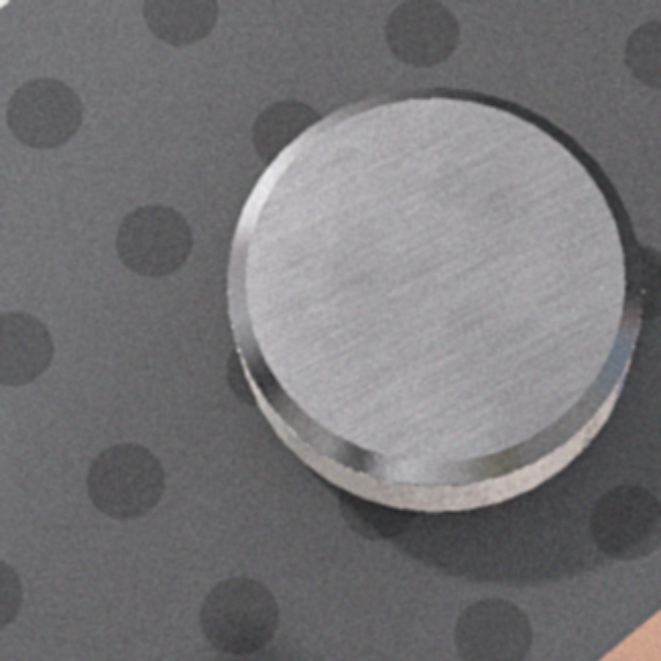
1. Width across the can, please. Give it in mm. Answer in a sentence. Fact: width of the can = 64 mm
For the can, the width is 64 mm.
